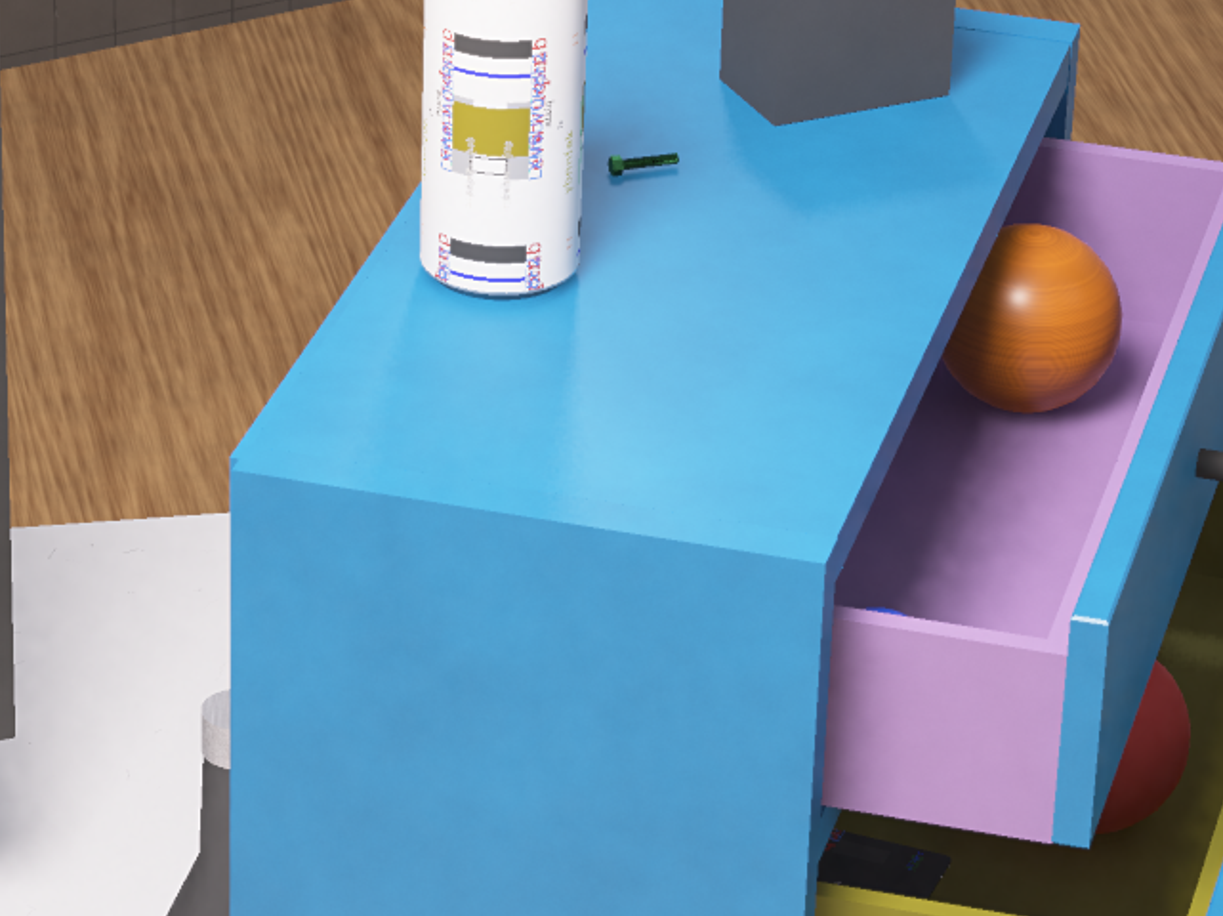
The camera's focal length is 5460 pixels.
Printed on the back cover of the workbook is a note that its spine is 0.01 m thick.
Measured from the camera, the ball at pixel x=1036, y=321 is 1.91 m away.
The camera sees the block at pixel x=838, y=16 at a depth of 1.92 m.
